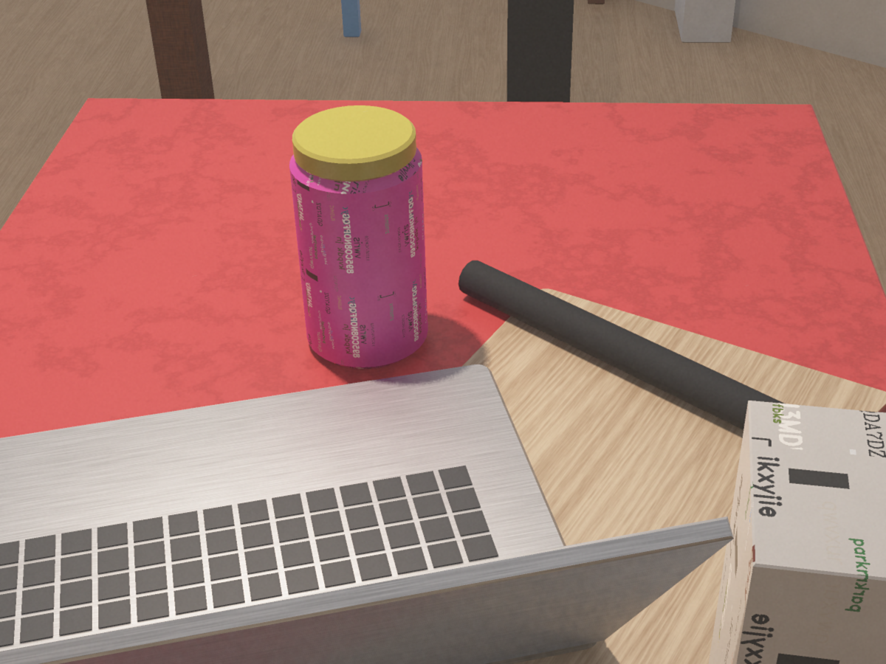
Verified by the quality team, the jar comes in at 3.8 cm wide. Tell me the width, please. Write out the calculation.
Actual size ~ 3.8 cm (your figure)
Answer: 3.8 cm
